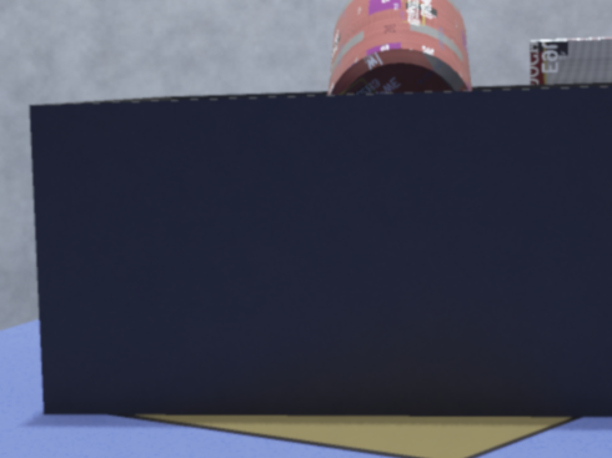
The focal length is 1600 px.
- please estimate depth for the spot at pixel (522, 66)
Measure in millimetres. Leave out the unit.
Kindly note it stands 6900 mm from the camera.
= 6900
